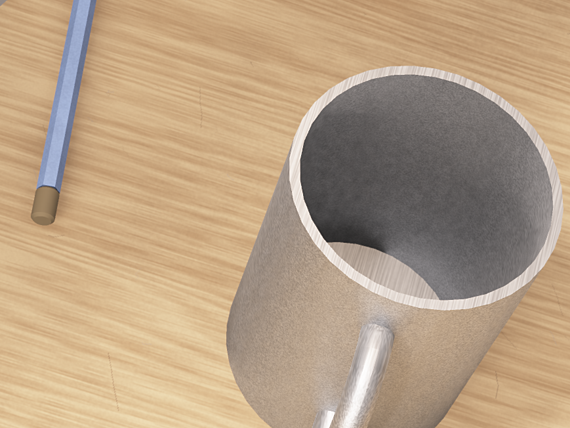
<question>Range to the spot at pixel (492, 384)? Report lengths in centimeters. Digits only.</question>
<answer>62.7</answer>
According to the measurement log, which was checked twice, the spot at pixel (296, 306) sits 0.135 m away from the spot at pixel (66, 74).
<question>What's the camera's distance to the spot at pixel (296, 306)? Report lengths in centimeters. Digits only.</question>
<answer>49.9</answer>
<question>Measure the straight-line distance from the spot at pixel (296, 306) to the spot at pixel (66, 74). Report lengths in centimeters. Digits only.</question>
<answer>13.5</answer>
